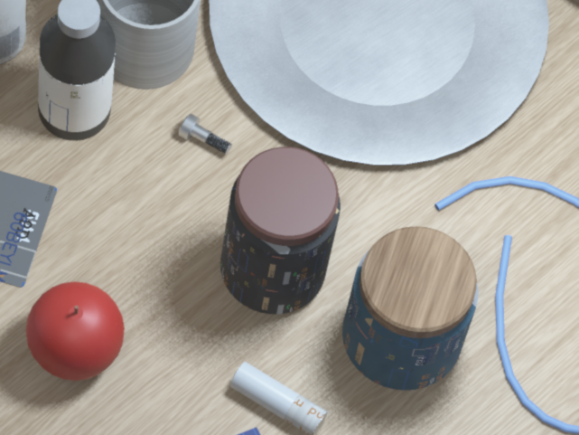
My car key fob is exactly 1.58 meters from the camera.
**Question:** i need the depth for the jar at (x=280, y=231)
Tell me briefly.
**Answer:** About 2.19 meters from the camera.

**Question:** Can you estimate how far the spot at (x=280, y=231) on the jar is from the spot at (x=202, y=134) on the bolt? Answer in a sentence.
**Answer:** The distance is about 0.18 meters.

